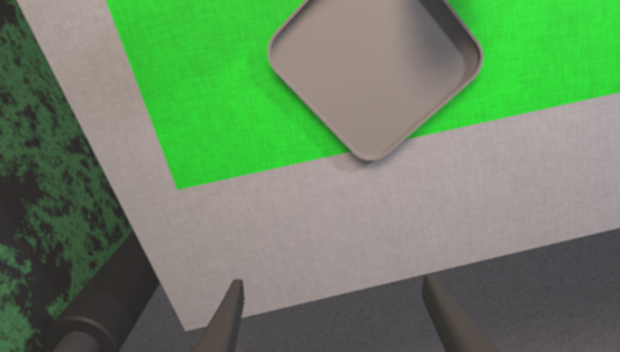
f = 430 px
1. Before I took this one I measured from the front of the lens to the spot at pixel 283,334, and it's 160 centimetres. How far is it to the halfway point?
80 centimetres
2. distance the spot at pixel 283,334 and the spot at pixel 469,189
123.4 centimetres
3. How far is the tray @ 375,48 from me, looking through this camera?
50.3 centimetres
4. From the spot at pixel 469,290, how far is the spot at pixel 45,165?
136.3 centimetres
